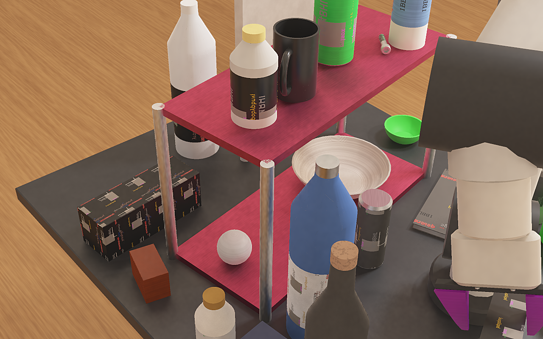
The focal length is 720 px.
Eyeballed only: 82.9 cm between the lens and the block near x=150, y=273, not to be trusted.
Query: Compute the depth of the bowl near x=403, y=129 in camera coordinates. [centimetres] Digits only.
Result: 149.8
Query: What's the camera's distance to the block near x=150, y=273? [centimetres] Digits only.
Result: 109.6
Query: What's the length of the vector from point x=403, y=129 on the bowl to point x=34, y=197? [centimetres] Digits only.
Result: 74.5
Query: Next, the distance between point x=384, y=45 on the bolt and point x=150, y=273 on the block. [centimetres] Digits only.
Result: 51.4
